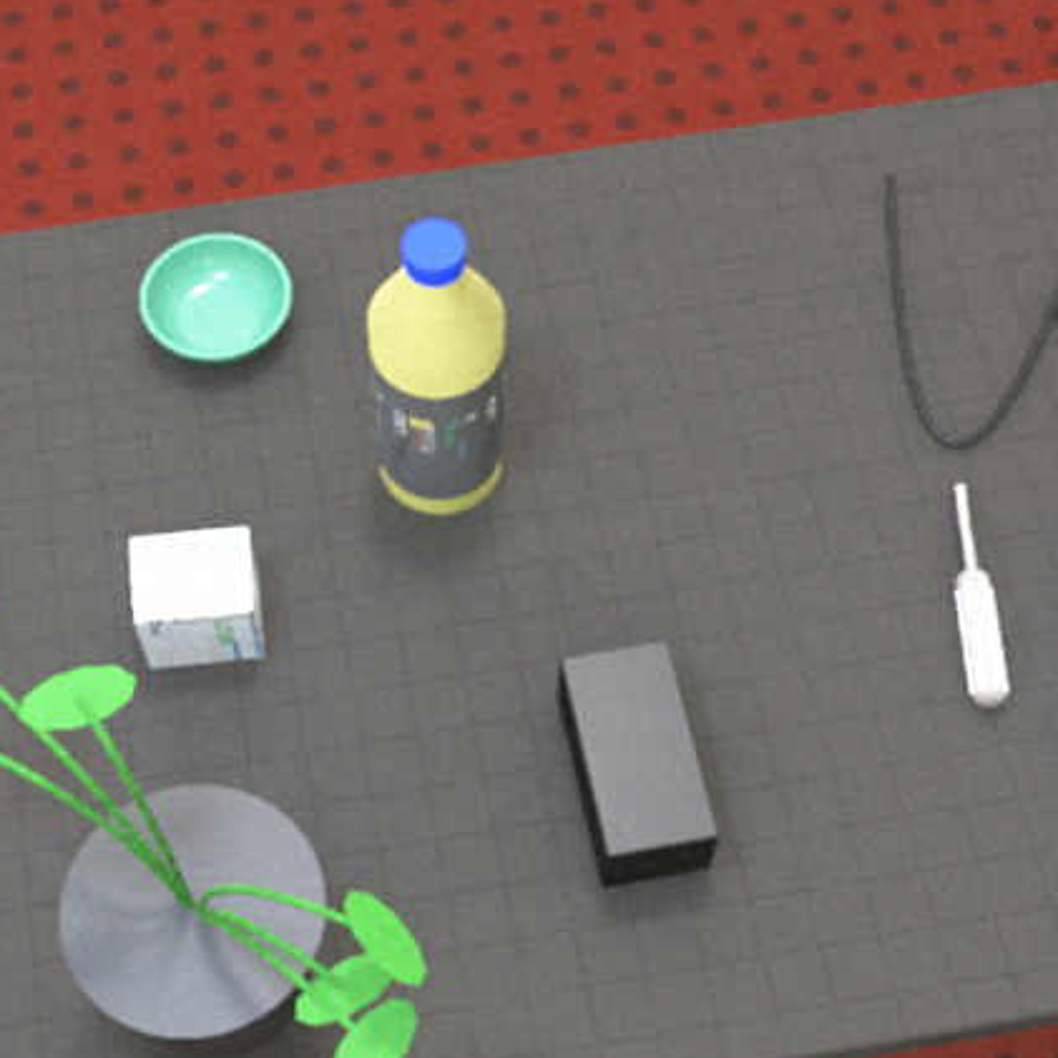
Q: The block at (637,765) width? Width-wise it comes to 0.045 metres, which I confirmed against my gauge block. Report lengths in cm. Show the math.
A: Physical span ≈ 4.5 cm (as stated)
So the width is 4.5 cm.
